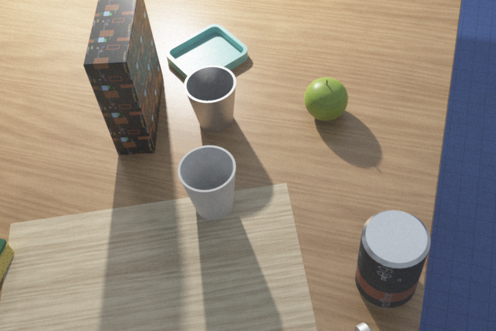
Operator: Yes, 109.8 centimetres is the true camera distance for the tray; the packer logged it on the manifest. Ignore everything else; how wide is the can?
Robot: 7.7 centimetres
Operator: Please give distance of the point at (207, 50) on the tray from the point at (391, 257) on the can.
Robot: 56.7 centimetres
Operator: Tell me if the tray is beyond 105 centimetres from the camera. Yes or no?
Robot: yes
